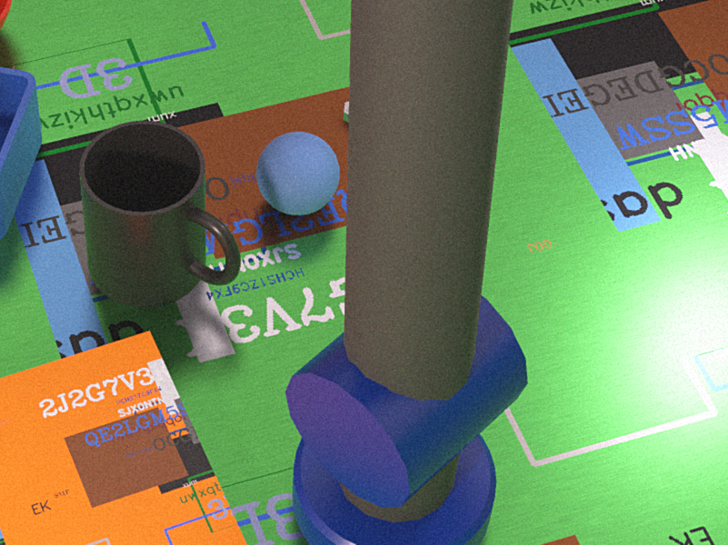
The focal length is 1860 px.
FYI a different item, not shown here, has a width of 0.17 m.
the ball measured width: 0.05 m.
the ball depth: 1.24 m.
